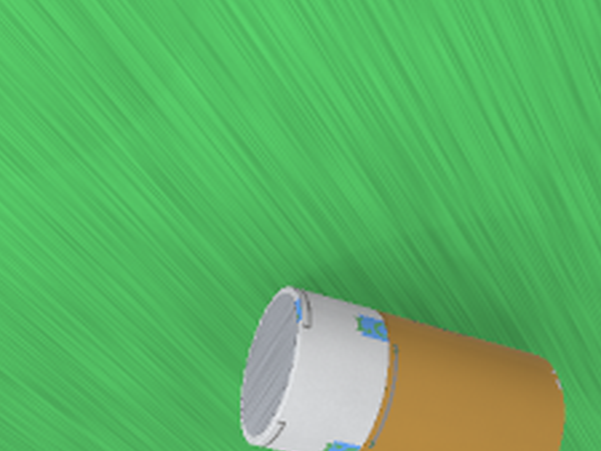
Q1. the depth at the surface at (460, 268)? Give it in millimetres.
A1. 188 millimetres

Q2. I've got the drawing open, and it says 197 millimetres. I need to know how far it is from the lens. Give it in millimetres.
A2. 197 millimetres

